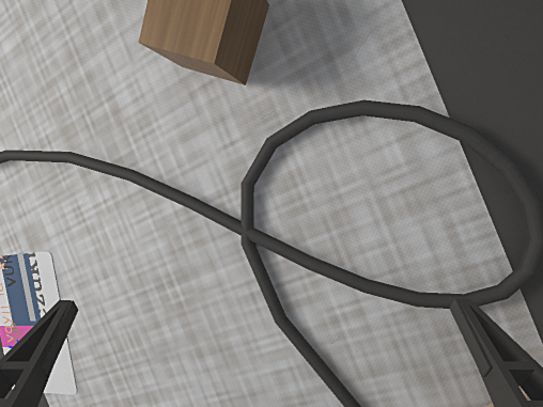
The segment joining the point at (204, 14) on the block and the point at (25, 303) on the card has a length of 191 mm.
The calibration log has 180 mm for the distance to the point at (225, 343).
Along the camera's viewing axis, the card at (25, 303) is 215 mm out.
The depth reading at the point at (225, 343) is 180 mm.
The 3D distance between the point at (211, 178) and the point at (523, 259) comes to 129 mm.
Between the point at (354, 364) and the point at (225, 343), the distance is 62 mm.
